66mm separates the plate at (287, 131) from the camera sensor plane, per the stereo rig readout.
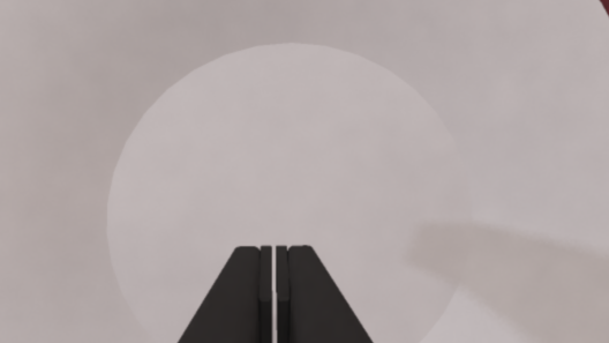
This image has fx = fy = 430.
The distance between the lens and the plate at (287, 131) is 66mm.
